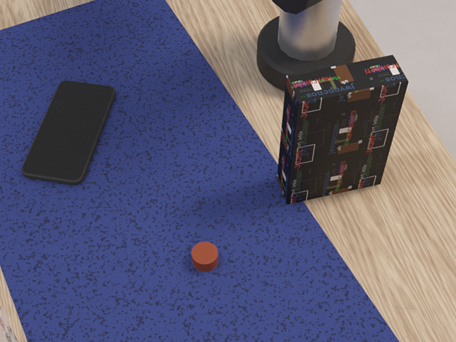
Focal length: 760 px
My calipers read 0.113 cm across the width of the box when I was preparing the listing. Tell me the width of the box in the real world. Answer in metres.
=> Roughly 0.113 m. The 0.113 cm figure must have the wrong number or unit.
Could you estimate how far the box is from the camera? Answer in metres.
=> Its depth is about 0.702 m.
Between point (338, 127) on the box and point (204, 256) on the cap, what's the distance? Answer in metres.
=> Roughly 0.177 m.
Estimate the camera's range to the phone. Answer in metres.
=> The camera is 0.839 m from the phone.
